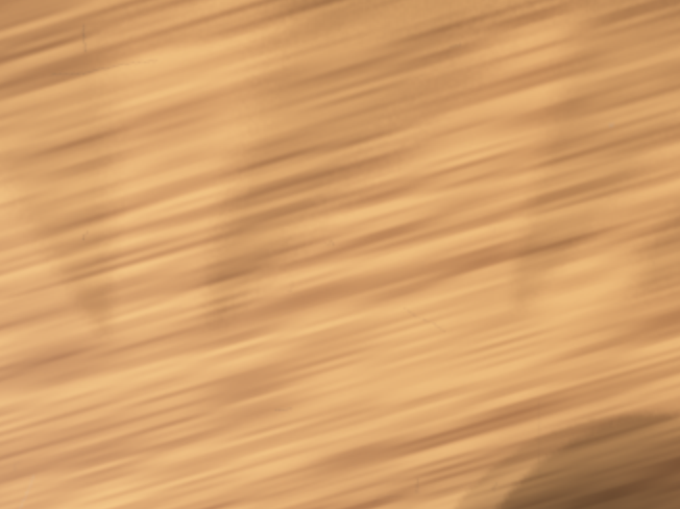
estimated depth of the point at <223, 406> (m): 0.212
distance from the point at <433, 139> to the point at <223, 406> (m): 0.072
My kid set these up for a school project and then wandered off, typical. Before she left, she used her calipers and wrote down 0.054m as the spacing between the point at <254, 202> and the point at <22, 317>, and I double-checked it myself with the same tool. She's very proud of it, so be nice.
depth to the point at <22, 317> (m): 0.198
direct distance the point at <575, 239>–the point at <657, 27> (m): 0.044
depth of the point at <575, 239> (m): 0.212
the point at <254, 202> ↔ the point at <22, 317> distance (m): 0.054
